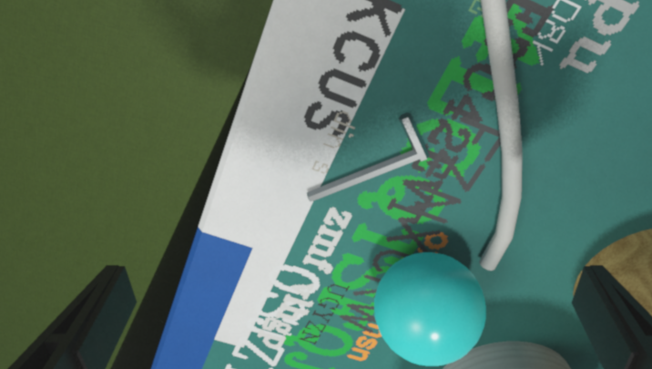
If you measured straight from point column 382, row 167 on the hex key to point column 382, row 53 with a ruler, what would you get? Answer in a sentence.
It's about 38 mm.
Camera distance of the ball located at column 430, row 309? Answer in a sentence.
The depth is 163 mm.
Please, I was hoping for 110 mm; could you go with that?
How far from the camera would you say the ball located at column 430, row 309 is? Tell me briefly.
Close to 163 mm.
